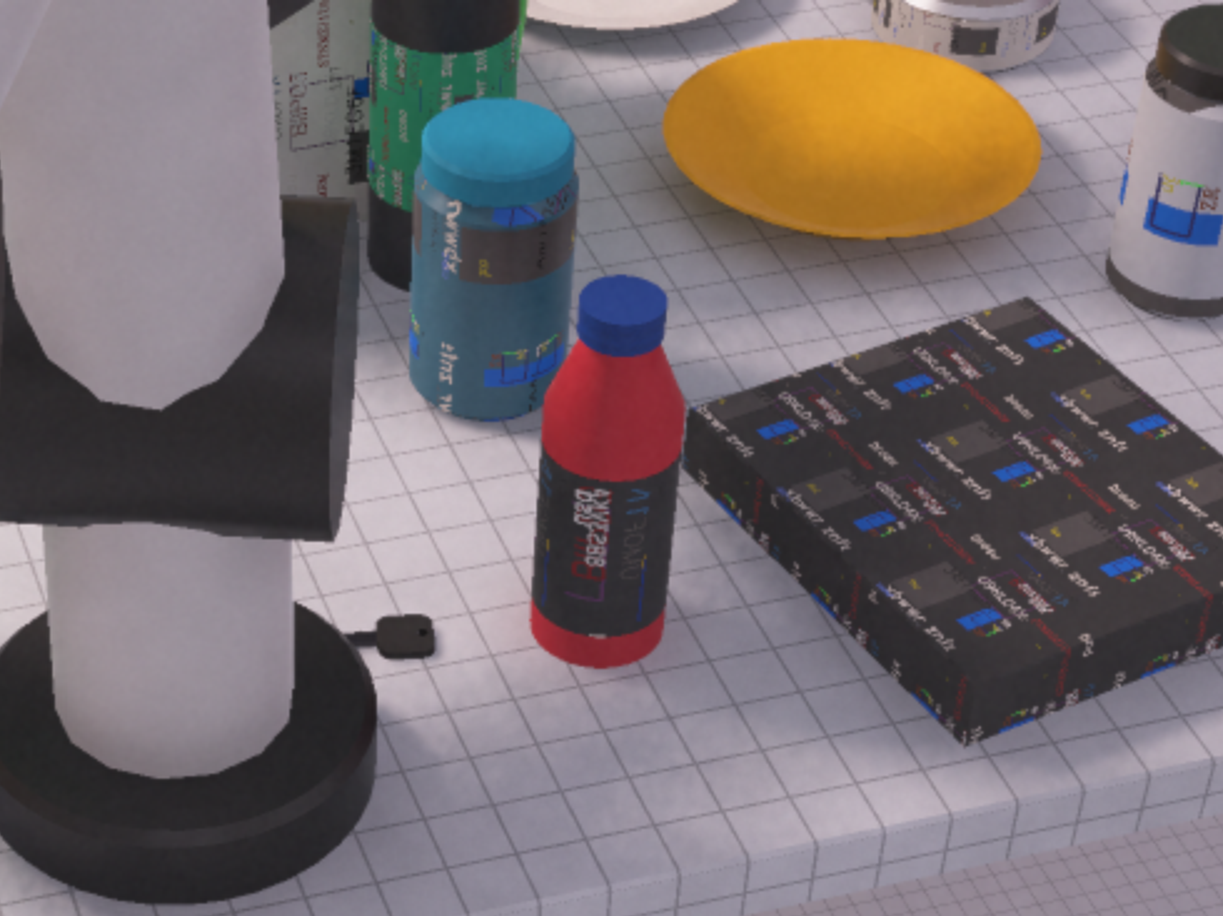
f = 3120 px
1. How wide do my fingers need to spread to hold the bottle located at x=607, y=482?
4.8 cm.
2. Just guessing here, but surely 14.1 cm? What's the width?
4.8 cm.
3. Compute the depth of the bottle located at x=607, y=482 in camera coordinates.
107.9 cm.
